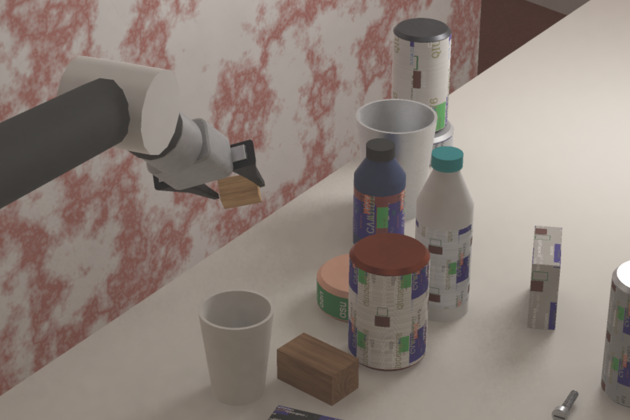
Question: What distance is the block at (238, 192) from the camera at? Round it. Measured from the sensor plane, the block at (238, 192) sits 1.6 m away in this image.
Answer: 1.6 m

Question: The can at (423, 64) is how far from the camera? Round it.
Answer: Approximately 1.8 m

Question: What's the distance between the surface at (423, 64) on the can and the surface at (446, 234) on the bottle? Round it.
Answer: Approximately 0.3 m

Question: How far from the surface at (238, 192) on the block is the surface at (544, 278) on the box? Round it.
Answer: Approximately 0.3 m

